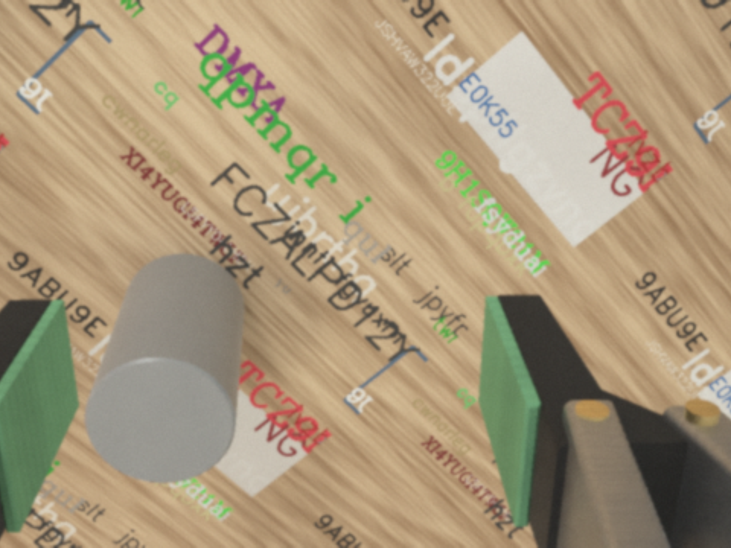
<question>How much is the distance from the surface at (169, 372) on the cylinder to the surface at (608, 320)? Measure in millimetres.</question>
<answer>177mm</answer>
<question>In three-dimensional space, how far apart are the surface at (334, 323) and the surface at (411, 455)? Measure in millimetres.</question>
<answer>70mm</answer>
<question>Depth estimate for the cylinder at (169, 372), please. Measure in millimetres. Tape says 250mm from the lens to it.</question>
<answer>250mm</answer>
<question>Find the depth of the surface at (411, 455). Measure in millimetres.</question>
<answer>363mm</answer>
